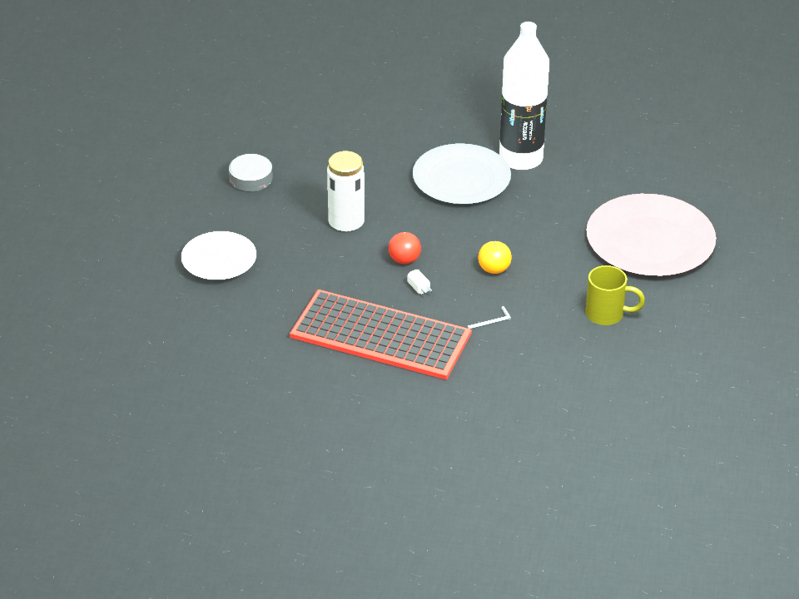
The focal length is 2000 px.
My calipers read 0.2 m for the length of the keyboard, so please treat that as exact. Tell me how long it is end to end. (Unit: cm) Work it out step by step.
Actual size ≈ 20.0 cm (given)
There's nothing to calculate: the length is 20.0 cm.
